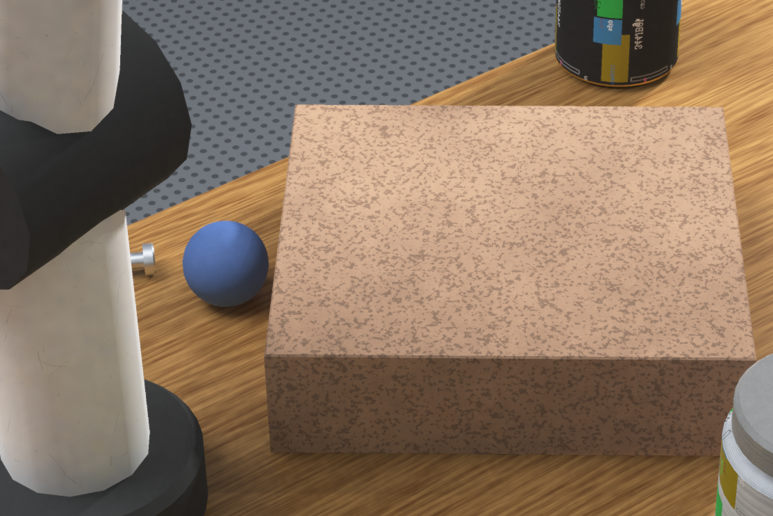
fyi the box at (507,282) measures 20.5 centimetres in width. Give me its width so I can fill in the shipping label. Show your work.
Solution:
Real size = 20.5 cm, as given
There's nothing to calculate: the width is 20.5 cm.
